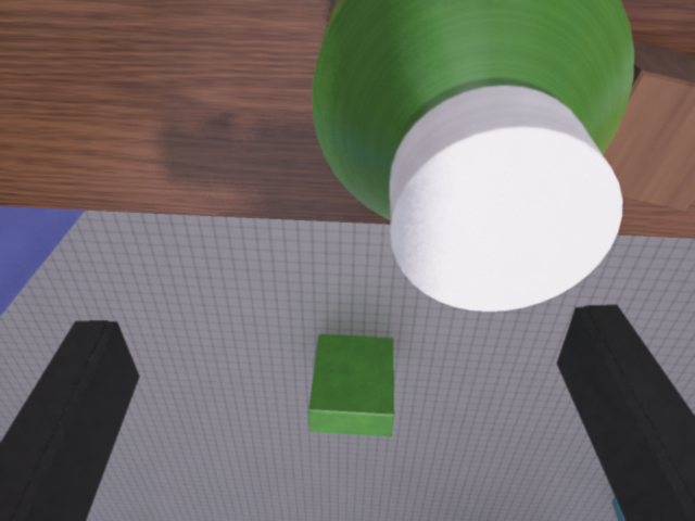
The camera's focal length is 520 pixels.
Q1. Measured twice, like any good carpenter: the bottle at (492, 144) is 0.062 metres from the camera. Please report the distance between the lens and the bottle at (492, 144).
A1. 0.062 metres

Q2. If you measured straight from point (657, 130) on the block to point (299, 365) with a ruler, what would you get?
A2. 1.65 metres

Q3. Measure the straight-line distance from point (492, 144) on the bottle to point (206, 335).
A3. 1.698 metres

